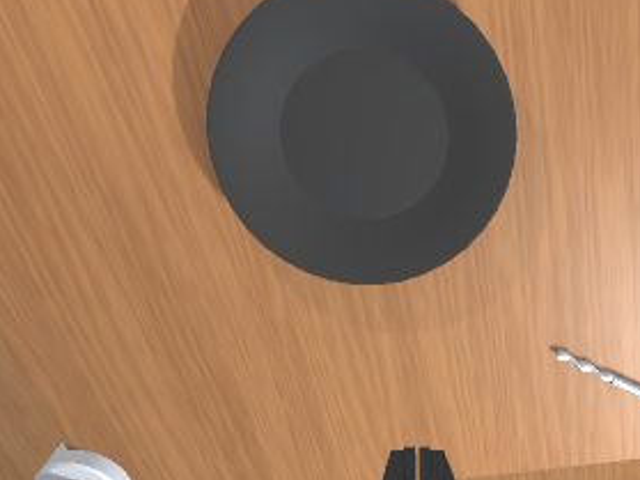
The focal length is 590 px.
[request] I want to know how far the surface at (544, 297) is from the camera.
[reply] Roughly 0.444 m from the viewpoint.
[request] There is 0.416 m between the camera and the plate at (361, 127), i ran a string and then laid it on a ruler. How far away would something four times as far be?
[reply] It works out to 1.664 m.
